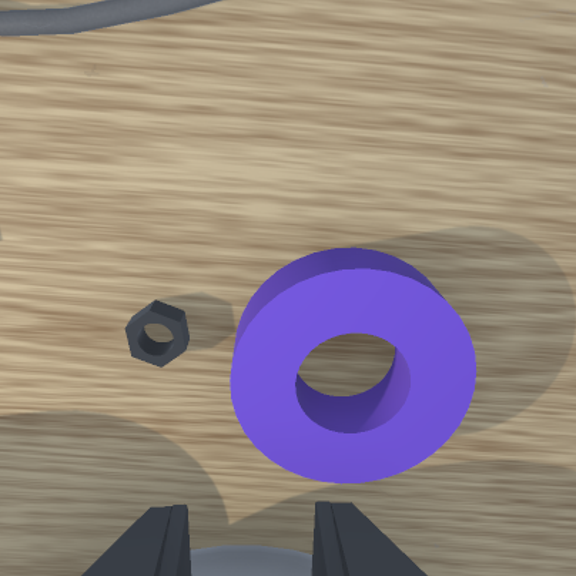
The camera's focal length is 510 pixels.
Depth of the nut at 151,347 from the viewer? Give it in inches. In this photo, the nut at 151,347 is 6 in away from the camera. 6
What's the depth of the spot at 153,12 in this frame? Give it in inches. 5
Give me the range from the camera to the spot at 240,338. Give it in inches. 5
